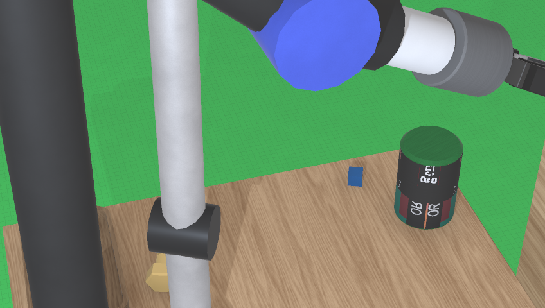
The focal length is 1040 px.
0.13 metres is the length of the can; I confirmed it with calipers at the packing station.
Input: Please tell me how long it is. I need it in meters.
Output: It's 0.13 metres long.
